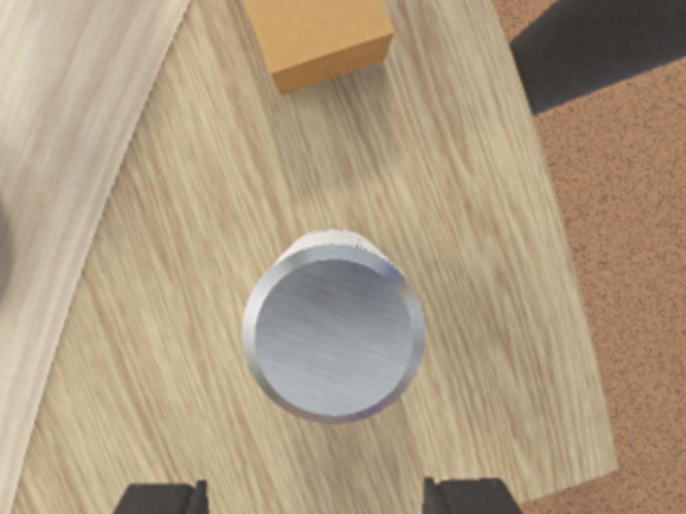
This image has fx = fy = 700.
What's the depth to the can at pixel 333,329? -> 19.6 centimeters
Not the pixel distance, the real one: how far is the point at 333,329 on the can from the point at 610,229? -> 118.9 centimeters
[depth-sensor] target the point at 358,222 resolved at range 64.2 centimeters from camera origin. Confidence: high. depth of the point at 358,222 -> 64.2 centimeters
